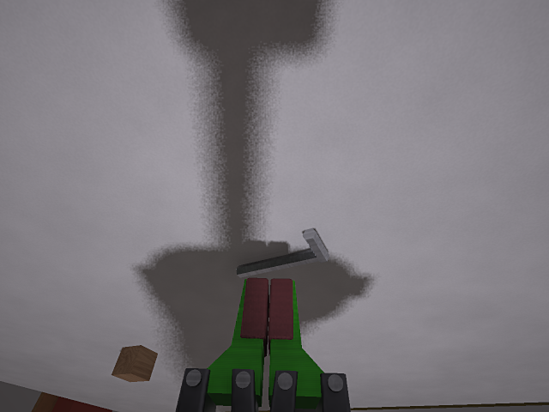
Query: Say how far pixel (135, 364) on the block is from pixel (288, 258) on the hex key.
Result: Approximately 19 centimeters.
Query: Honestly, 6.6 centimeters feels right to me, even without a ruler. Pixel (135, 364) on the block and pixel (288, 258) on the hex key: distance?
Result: Close to 19 centimeters.
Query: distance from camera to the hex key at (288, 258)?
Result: Close to 13.7 centimeters.
